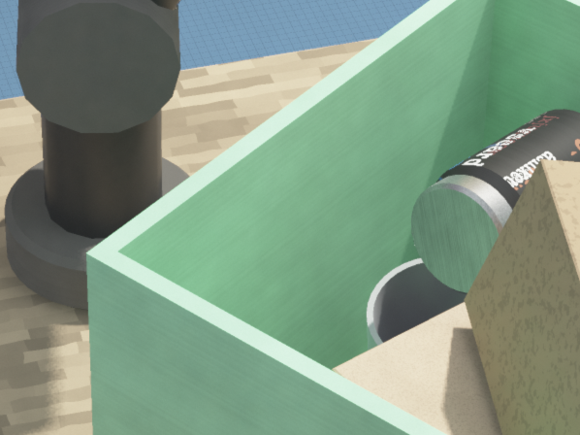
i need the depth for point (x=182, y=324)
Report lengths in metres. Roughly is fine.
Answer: 1.15 metres
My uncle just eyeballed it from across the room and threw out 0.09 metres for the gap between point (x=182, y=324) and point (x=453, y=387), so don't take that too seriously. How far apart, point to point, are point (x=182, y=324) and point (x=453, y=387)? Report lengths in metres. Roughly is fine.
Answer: 0.13 metres
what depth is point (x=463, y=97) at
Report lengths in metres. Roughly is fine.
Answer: 1.37 metres
